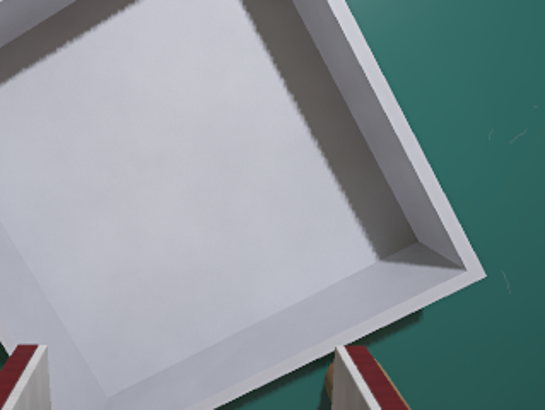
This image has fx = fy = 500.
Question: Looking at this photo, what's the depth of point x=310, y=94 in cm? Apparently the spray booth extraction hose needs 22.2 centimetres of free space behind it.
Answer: 26.4

